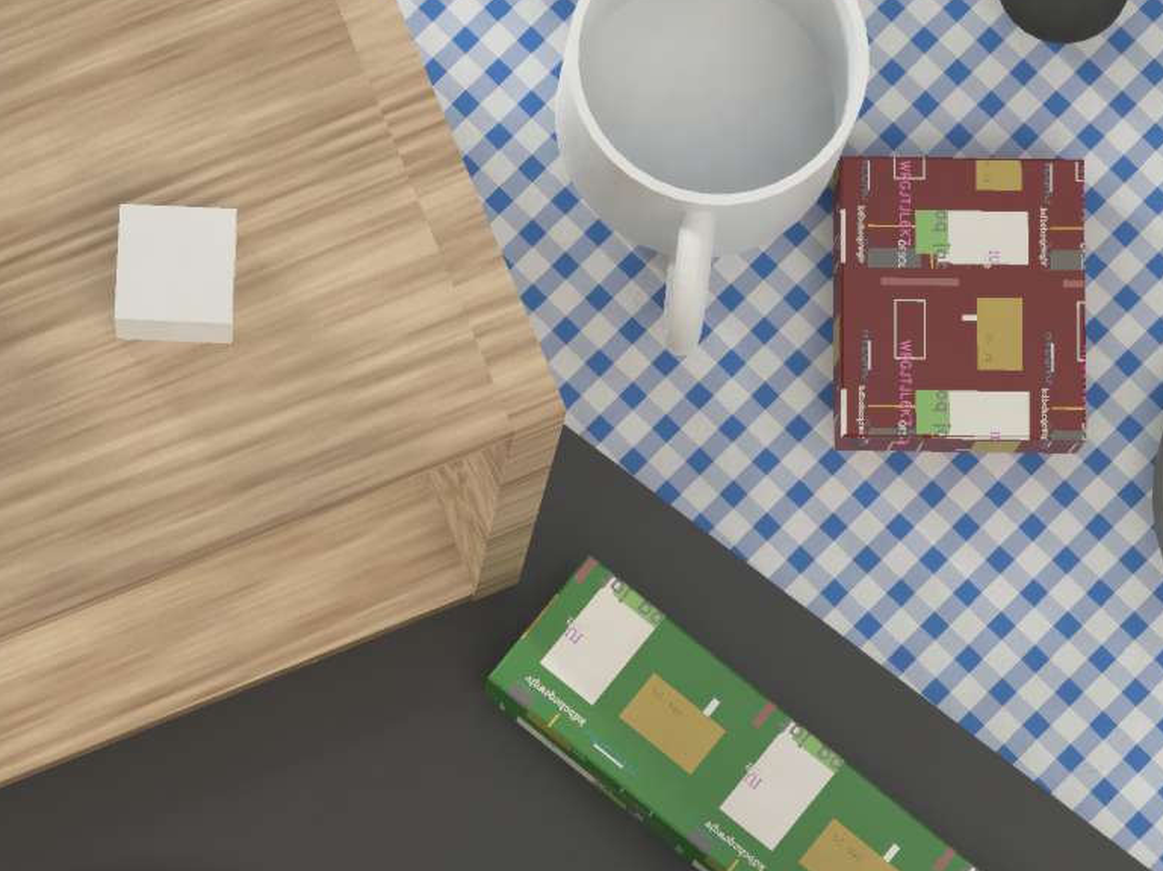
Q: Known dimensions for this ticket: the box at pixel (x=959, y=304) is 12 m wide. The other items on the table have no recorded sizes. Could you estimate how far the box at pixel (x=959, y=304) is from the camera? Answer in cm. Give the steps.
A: 12 m can't be right, so I'll go by the picture.
Physical size ≈ 7.2 cm
Edge pixels: (834, 304), (1085, 304)
Apparent size = 1085 − 834 = 251 px
Focal length ≈ 6520 px
Depth = focal length × physical size ÷ apparent size = 6520 × 7.2 ÷ 251 = 187.0 cm
